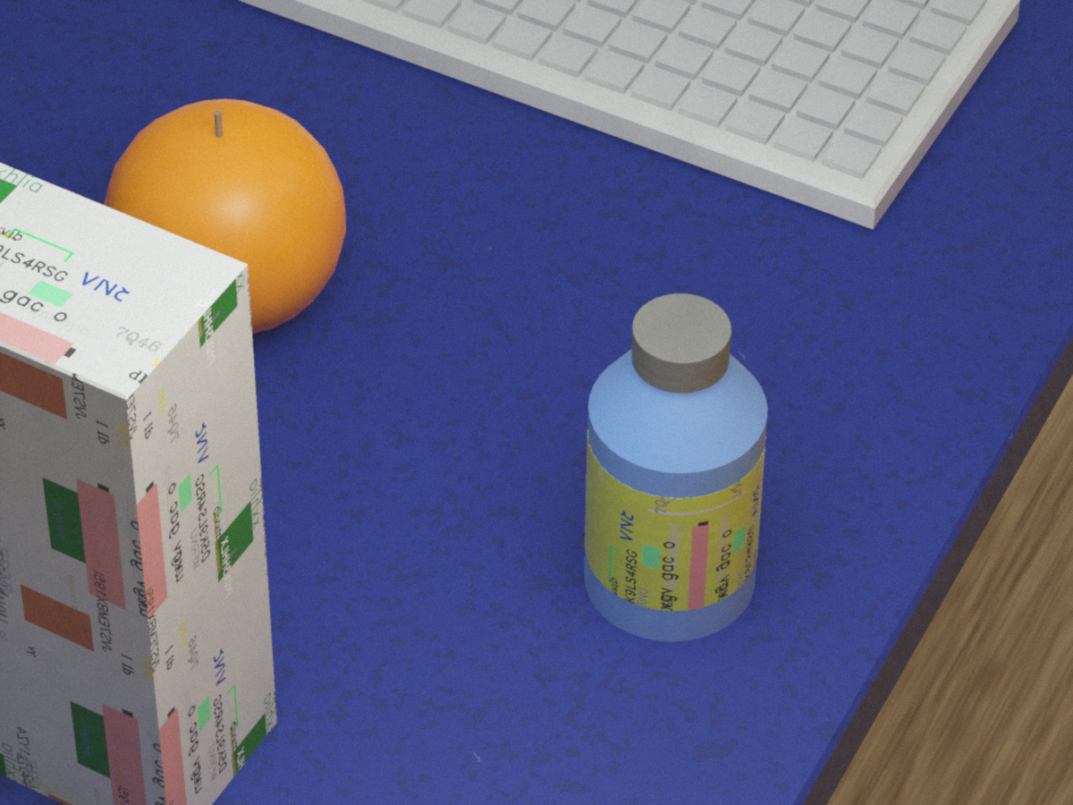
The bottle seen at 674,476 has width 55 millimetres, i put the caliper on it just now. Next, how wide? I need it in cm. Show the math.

Physical size ~ 5.5 cm (from the question)
So the width is 5.5 cm.
